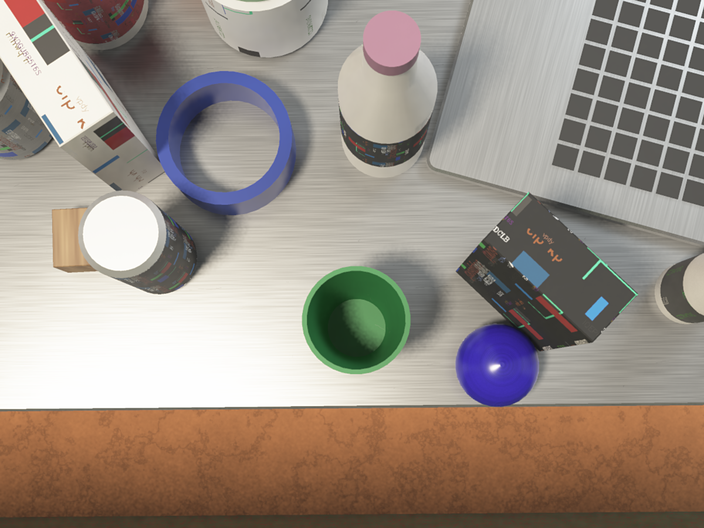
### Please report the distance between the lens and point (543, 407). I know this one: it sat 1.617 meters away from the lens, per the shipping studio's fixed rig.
1.617 meters

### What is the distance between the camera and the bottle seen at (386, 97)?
0.622 meters

